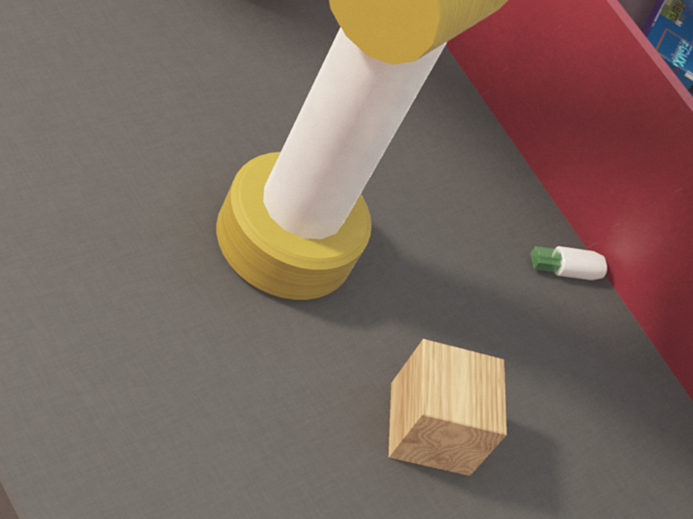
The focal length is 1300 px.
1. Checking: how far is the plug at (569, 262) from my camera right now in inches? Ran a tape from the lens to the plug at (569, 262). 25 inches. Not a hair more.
25
